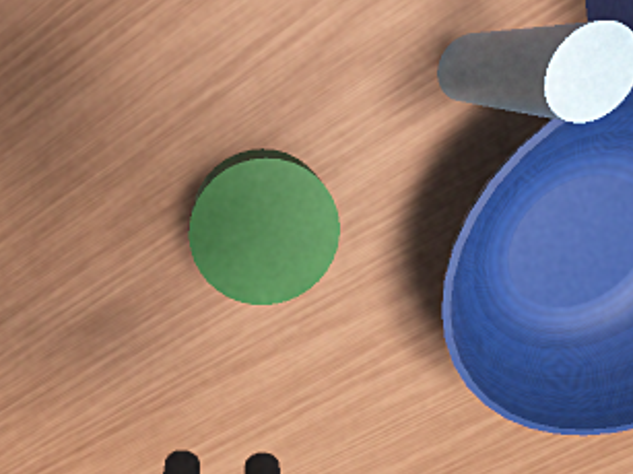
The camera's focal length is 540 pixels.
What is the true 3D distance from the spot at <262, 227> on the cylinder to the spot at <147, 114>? 62 mm
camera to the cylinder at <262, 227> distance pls 208 mm
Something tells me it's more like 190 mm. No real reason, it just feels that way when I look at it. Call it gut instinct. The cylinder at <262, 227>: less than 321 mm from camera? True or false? True
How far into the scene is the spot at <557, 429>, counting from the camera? 233 mm
